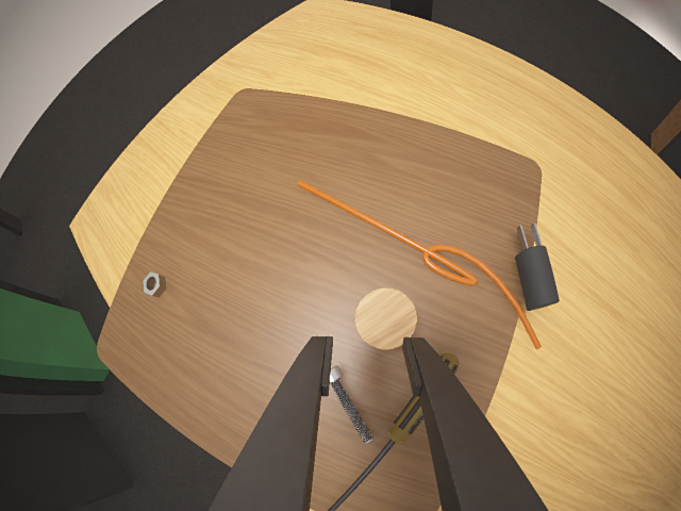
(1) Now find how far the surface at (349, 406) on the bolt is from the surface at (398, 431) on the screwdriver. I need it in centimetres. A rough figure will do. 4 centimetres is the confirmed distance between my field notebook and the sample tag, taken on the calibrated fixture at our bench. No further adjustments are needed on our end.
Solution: about 4 centimetres
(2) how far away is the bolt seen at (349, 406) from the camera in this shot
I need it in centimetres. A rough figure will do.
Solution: about 18 centimetres
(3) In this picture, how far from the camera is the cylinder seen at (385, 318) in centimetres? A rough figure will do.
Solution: about 18 centimetres
